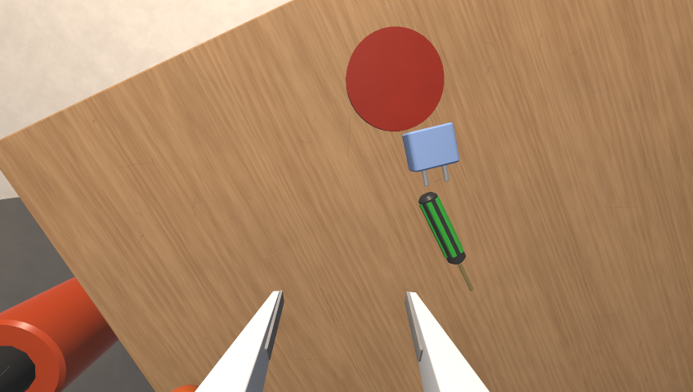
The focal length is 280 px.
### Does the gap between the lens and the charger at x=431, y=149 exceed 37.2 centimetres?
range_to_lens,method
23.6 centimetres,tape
No

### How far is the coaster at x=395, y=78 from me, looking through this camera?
It's 24.4 centimetres away.

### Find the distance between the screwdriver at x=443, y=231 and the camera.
The camera is 25.2 centimetres from the screwdriver at x=443, y=231.

